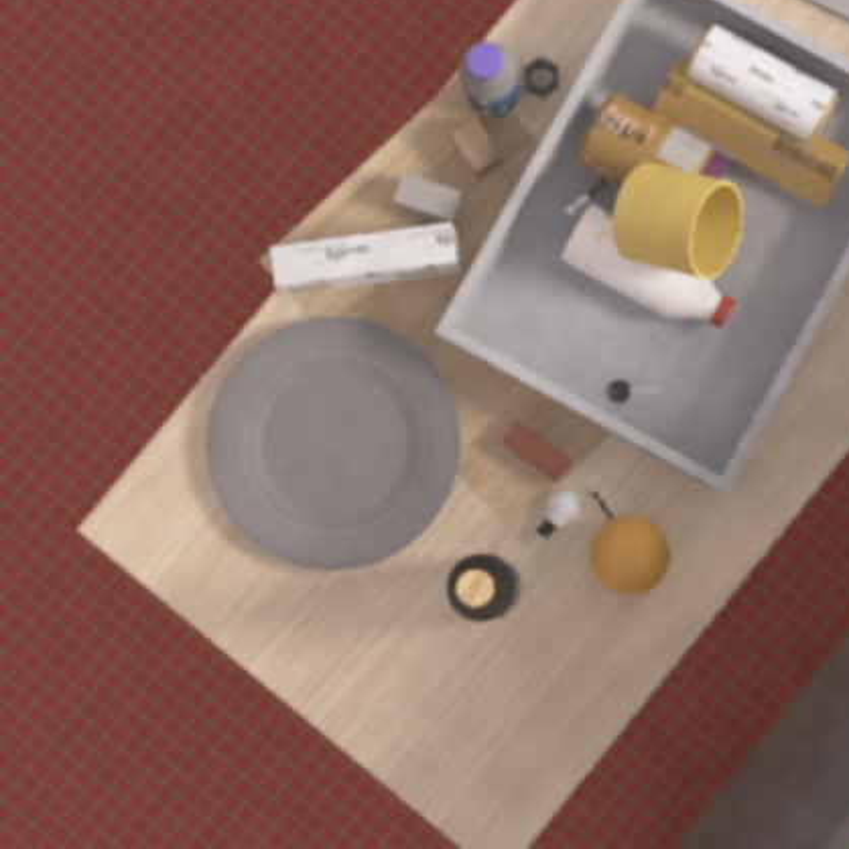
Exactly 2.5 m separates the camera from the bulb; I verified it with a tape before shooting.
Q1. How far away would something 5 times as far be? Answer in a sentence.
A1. That would be 12.5 m.

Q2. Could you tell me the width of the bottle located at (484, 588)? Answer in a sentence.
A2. The physical width of the bottle located at (484, 588) comes out to 0.07 m.

